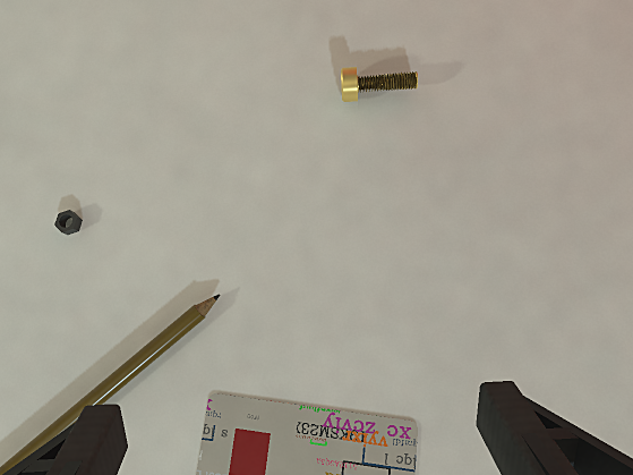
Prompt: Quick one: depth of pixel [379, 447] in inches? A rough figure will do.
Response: approx. 8 inches

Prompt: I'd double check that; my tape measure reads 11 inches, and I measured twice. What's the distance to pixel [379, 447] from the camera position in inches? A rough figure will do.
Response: 11 inches

